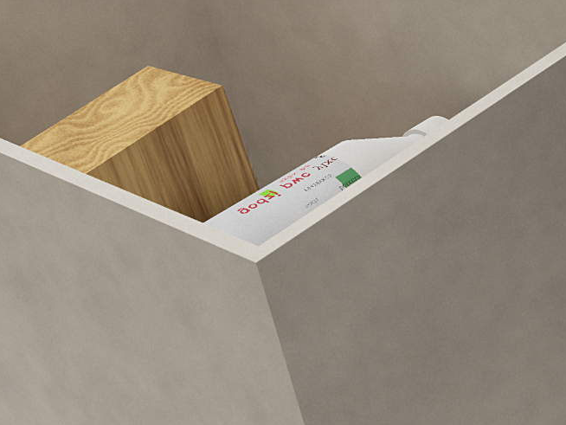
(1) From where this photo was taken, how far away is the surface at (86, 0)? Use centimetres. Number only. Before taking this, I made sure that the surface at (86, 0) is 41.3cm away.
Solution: 41.3
